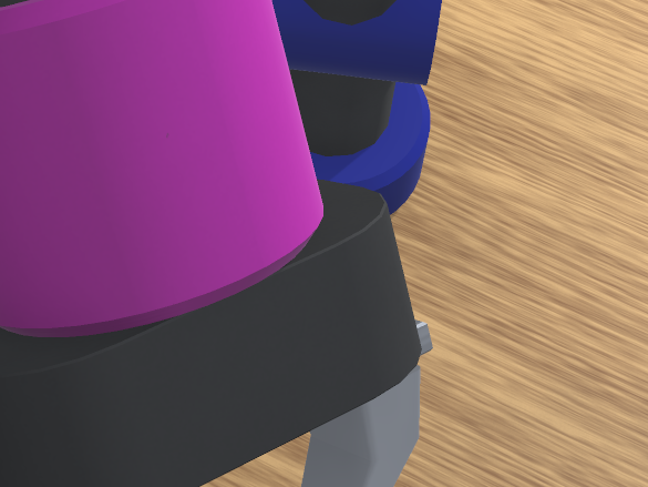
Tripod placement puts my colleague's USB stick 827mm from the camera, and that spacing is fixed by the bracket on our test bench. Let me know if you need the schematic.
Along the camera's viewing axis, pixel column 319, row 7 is 664mm out.
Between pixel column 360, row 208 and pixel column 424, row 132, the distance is 457mm.
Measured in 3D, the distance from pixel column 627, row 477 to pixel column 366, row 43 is 203mm.
